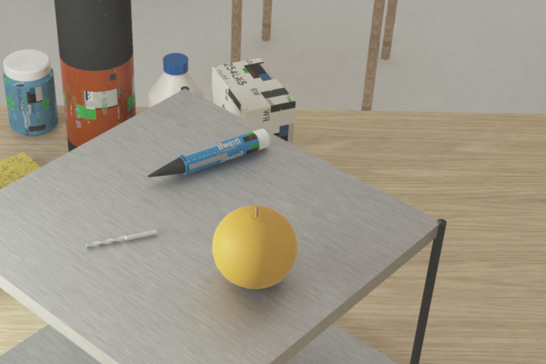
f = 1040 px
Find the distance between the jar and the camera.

approximately 1.33 m

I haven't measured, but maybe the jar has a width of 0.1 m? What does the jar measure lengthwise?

approximately 0.11 m

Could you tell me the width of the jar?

approximately 0.06 m

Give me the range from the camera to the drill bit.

approximately 0.89 m

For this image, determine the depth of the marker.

approximately 0.97 m

